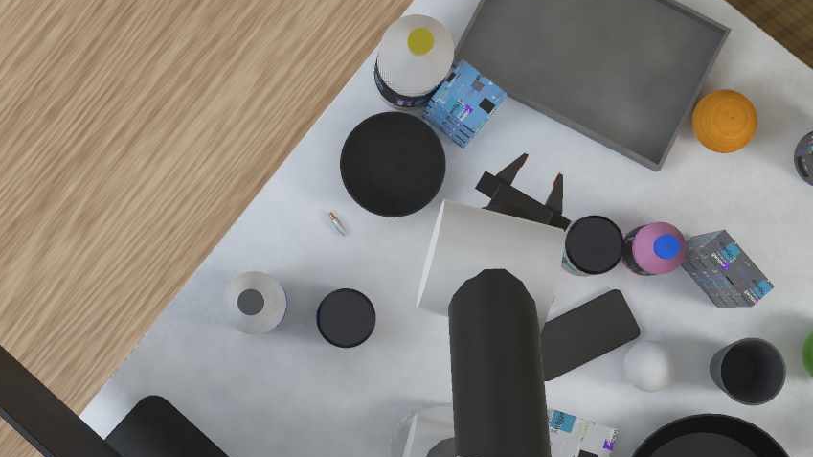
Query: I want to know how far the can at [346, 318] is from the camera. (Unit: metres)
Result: Maybe 2.19 m.
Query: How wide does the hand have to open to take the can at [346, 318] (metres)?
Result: 0.07 m wide.
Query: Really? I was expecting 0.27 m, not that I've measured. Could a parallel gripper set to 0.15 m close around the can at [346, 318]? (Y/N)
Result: Y
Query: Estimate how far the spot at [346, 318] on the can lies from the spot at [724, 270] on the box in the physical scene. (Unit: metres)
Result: It comes to 0.46 m.
